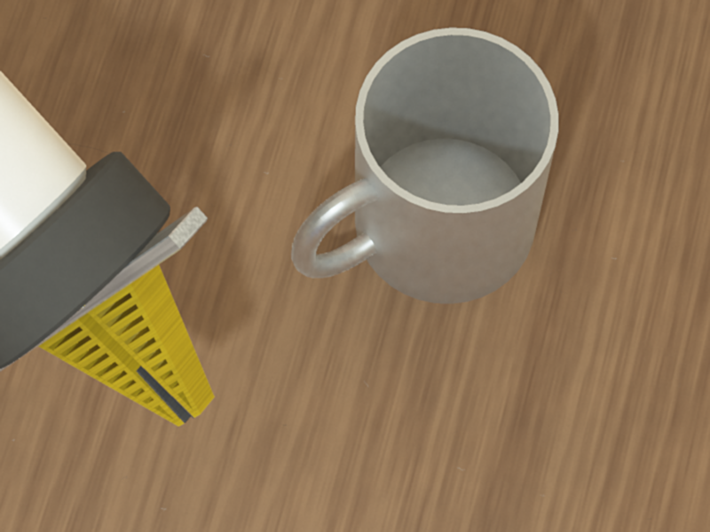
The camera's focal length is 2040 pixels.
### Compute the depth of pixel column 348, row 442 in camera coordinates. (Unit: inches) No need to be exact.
Around 33 inches.

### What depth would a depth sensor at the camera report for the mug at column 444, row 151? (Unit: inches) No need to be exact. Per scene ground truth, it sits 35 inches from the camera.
35 inches.

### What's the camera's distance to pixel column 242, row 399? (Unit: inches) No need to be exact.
Around 34 inches.

